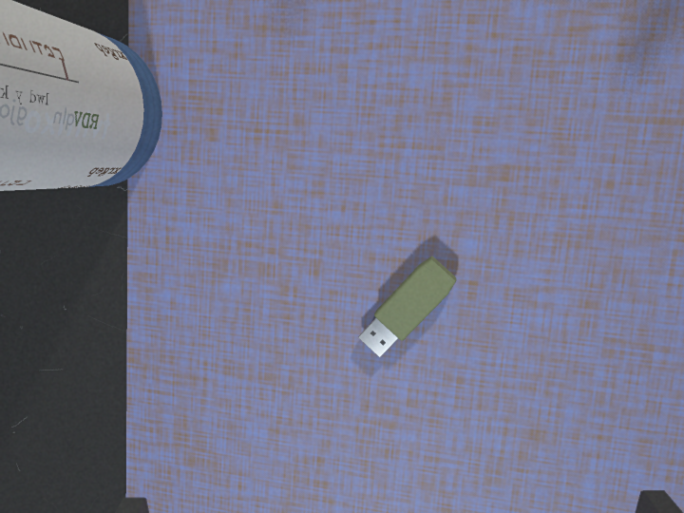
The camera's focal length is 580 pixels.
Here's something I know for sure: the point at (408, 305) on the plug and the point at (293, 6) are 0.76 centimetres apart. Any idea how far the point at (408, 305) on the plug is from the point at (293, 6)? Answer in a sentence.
Roughly 12.6 centimetres. The 0.76 centimetres figure must have the wrong number or unit.
